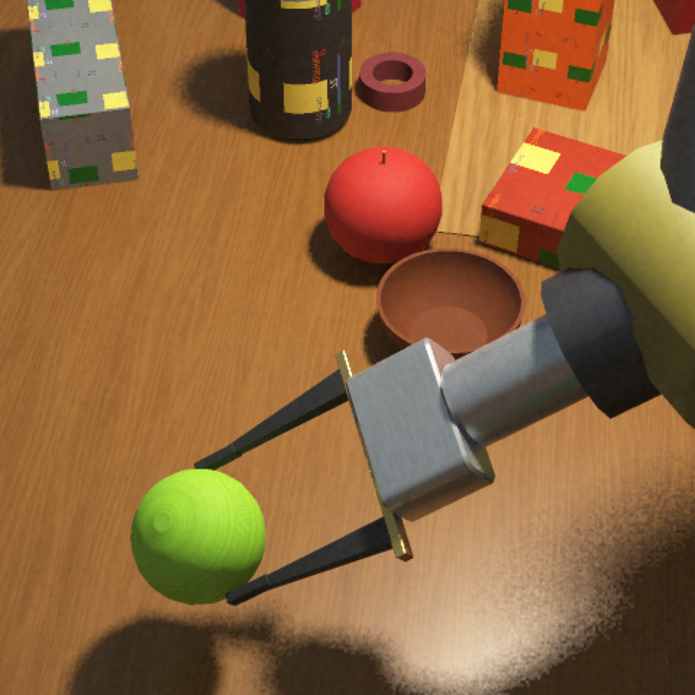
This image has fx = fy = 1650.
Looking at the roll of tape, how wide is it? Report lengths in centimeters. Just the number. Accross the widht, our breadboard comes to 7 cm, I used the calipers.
5.1
